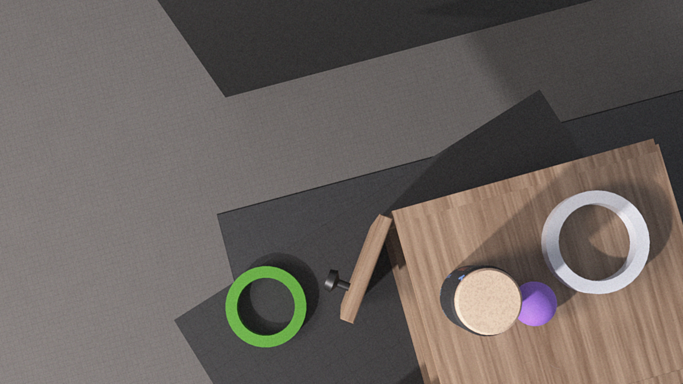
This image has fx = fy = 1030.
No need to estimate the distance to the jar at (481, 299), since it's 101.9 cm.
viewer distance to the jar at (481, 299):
101.9 cm
